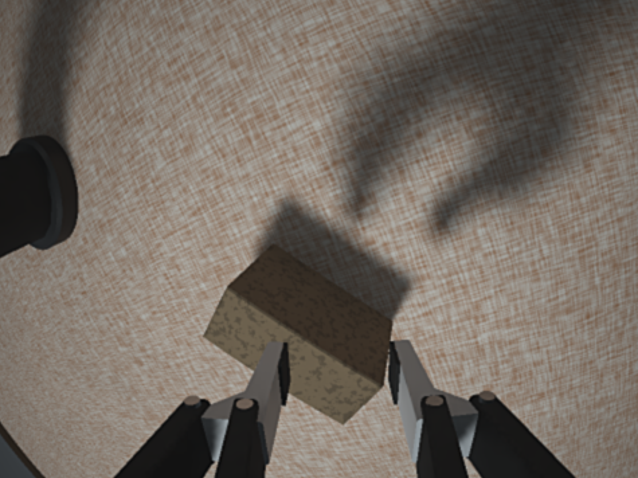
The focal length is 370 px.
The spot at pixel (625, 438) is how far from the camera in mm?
189 mm.
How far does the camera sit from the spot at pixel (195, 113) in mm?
195 mm.
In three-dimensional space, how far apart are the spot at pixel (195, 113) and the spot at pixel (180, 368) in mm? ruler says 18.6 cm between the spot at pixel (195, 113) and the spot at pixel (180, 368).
186 mm.
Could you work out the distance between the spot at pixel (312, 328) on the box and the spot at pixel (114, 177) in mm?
167 mm.
